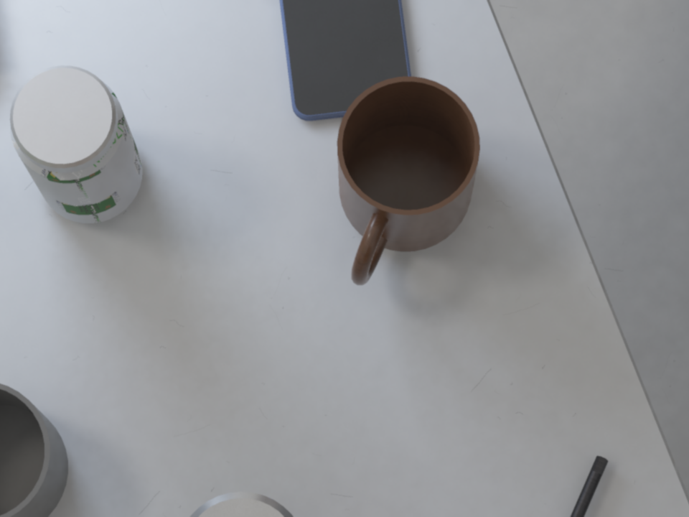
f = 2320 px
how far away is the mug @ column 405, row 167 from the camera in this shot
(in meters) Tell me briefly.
Somewhere near 1.44 metres.
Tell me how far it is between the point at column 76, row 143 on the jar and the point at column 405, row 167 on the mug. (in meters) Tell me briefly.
~0.23 metres
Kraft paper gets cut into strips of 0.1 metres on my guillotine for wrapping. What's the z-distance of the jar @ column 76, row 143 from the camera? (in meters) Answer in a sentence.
The depth is 1.3 metres.
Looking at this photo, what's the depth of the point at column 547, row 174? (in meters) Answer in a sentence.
The depth is 1.44 metres.
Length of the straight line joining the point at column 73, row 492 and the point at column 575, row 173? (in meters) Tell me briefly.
Roughly 1.01 metres in a straight line.
